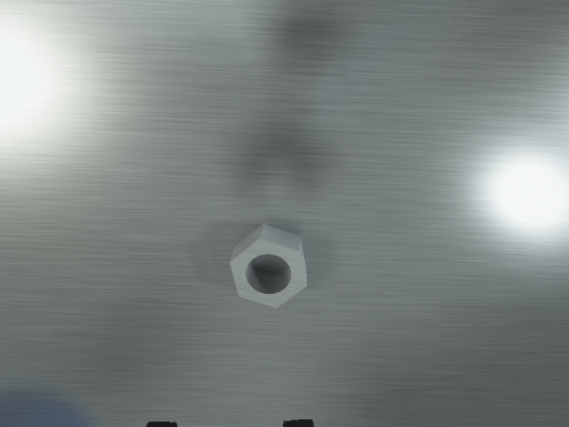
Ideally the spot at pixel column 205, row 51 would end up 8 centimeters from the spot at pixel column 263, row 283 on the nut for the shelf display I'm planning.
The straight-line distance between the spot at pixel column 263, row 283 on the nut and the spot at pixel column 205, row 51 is 11 centimeters.
